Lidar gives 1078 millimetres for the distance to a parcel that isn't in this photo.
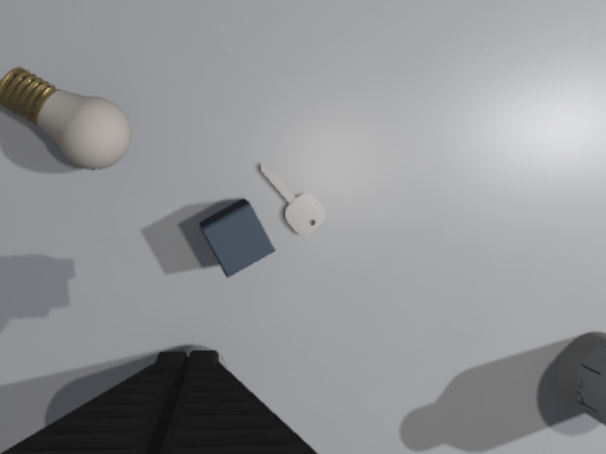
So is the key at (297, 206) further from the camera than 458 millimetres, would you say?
No
